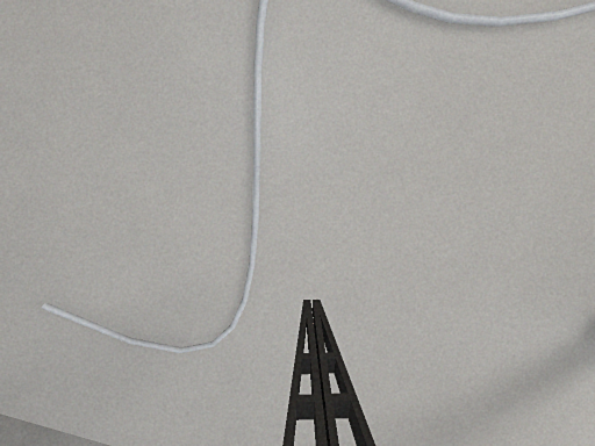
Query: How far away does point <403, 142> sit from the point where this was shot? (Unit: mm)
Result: approx. 174 mm
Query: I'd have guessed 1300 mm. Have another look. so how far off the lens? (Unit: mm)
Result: approx. 174 mm
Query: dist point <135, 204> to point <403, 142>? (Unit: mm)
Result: approx. 163 mm
